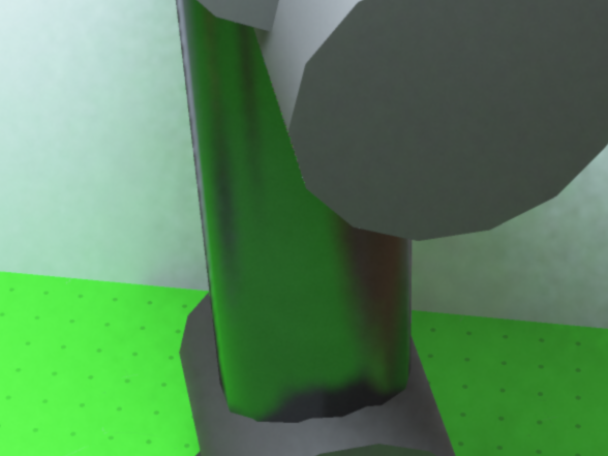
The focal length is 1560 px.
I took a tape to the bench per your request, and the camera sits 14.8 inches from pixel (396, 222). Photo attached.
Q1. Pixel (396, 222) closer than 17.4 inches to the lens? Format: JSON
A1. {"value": true}

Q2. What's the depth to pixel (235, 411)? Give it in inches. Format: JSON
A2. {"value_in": 19.6}

